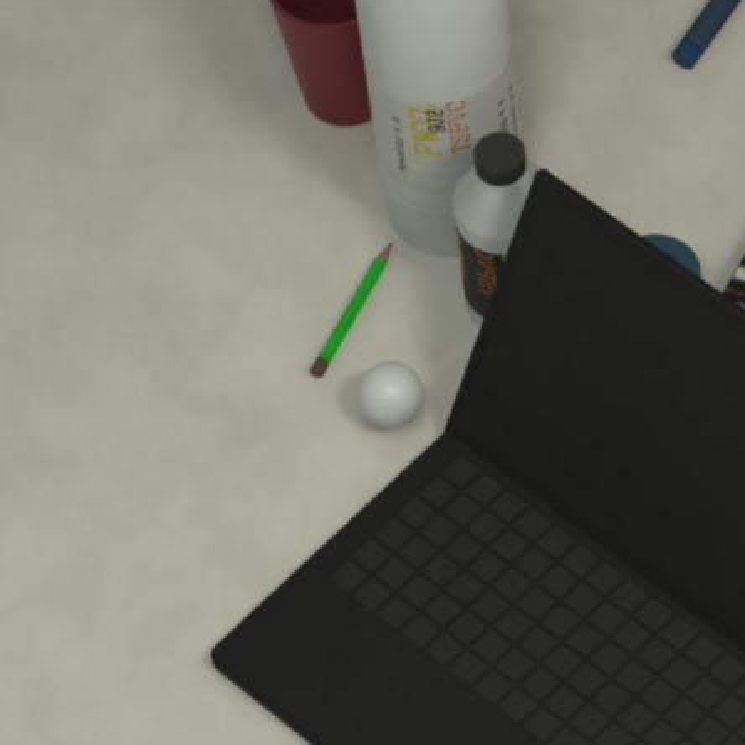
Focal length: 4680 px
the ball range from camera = 275 cm
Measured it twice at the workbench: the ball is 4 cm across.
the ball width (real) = 4 cm
